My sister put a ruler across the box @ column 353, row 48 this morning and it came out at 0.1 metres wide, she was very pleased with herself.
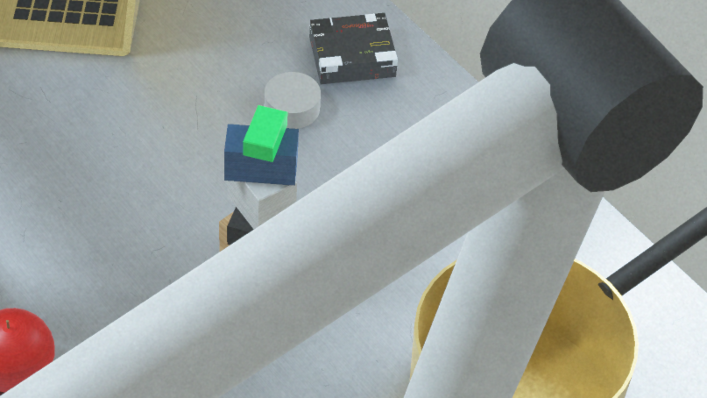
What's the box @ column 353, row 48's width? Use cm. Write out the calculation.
Physical span: about 10.0 cm (your figure)
So the width is 10.0 cm.
